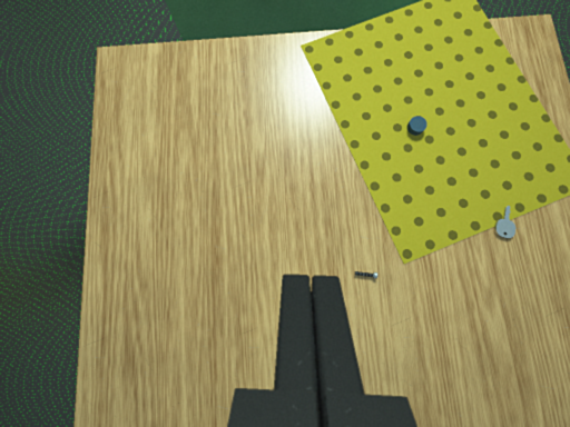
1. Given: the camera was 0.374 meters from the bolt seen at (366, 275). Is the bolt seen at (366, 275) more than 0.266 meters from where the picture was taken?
Yes
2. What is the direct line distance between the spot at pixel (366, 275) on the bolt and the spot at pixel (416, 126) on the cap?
Straight line: 0.202 meters.
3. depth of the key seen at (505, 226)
The depth is 0.383 meters.
